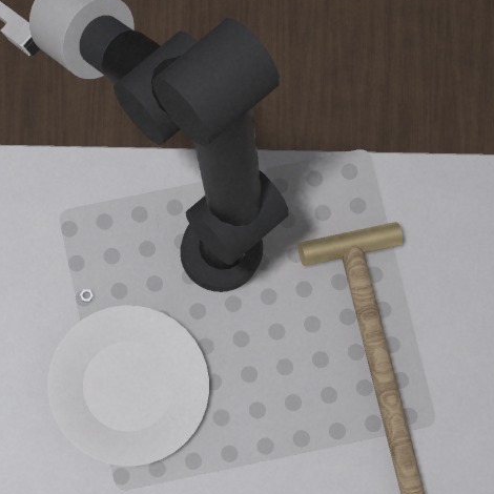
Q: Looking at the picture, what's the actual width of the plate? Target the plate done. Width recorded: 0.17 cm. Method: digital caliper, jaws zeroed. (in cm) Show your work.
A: 0.17 cm can't be right, so I'll go by the picture.
Depth ≈ 125.7 cm
Edges: (47, 385), (208, 385)
Apparent span = 208 − 47 = 161 px
Focal length ≈ 1160 px
True span = depth × apparent span / focal length = 125.7 × 161 / 1160 = 17.4 cm
